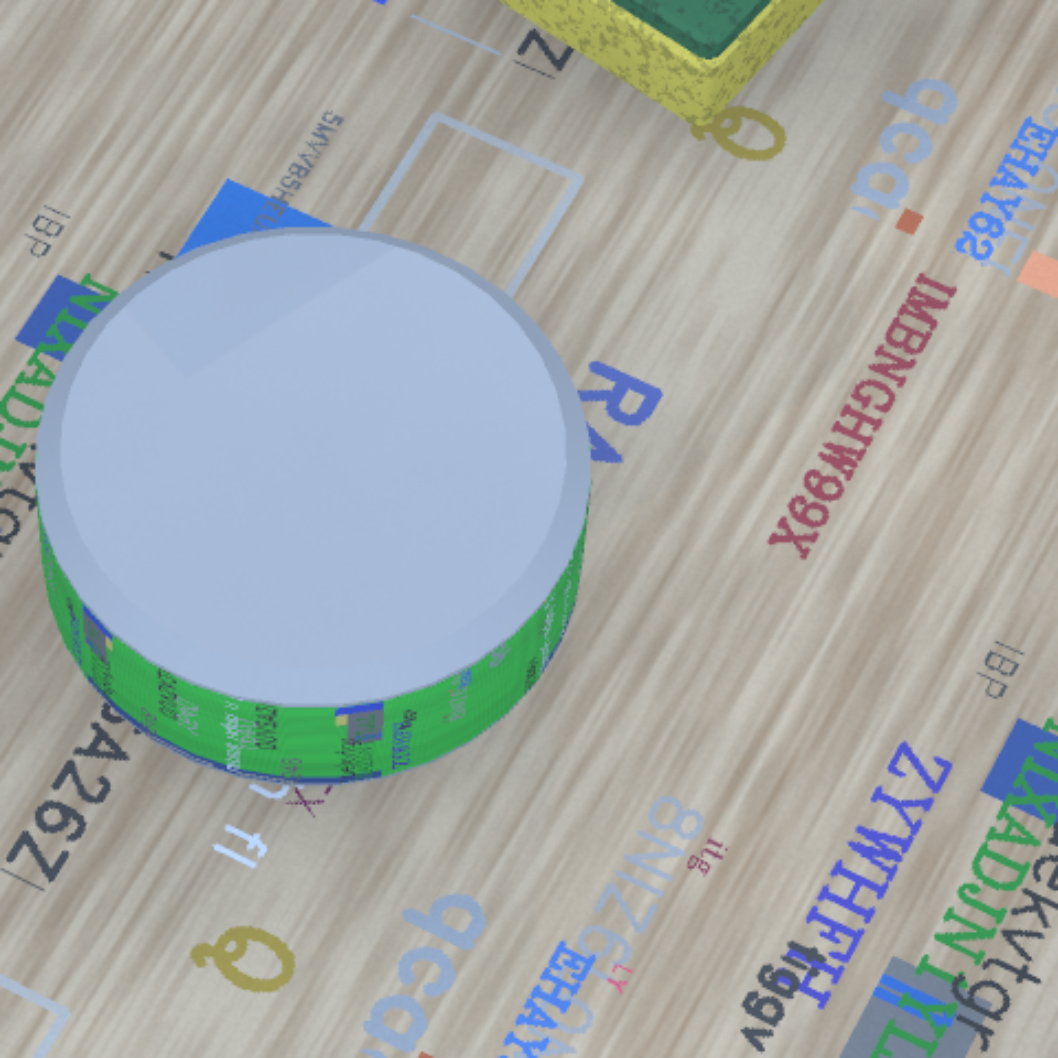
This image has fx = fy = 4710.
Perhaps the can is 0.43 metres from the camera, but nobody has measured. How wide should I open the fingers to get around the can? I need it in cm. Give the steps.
Depth ~ 71.4 cm
Opposite edges: (38, 506), (587, 506)
Size in pixels = 587 - 38 = 549 px
Physical size = depth * size in pixels / focal length = 71.4 * 549 / 4710 = 8.3 cm
